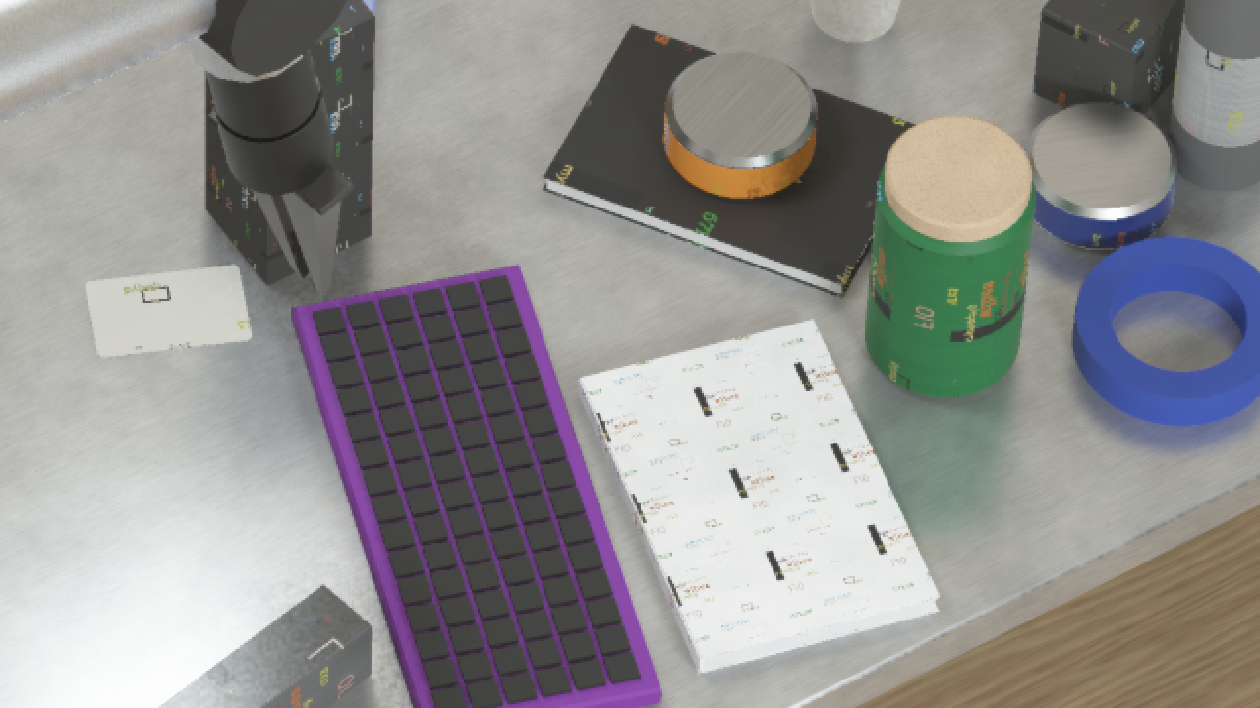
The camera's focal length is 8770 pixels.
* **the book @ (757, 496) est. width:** 0.5ft
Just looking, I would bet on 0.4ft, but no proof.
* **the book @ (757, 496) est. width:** 0.5ft
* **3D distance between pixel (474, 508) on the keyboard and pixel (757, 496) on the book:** 0.5ft
